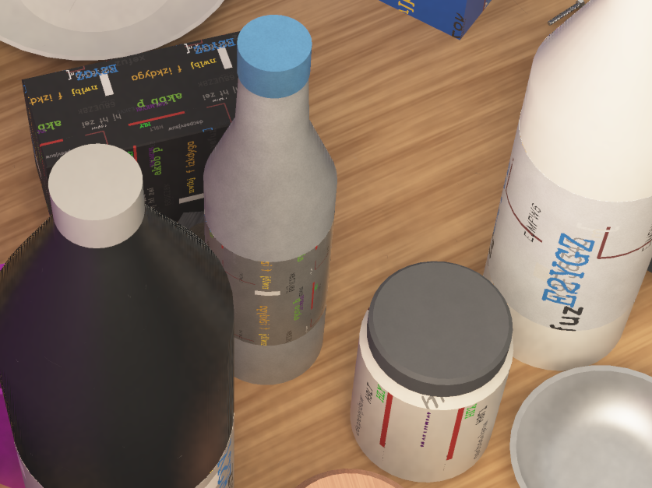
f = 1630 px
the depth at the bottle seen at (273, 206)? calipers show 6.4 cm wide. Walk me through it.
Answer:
Real span ≈ 6.4 cm (from the question)
Edges: (204, 200), (335, 200)
Span in the image = 335 - 204 = 131 px
Distance = focal length · real span / span in the image = 1630 · 6.4 / 131 = 79.6 cm
